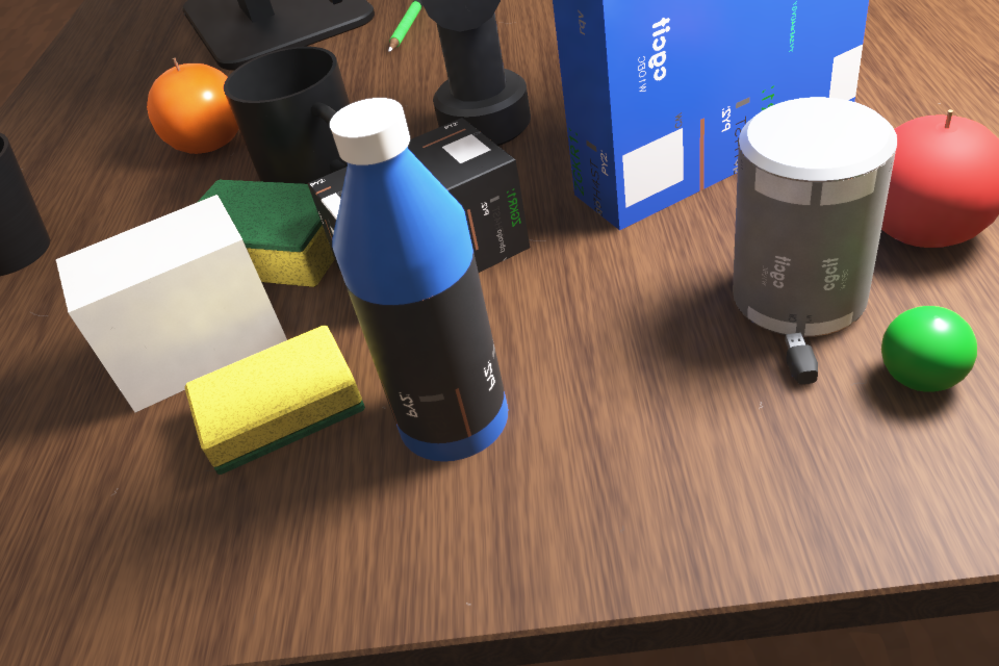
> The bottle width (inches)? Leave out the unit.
2.3
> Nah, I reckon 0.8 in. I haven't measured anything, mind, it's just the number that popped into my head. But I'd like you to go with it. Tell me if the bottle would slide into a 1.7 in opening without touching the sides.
No
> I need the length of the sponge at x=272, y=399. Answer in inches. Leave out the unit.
3.4
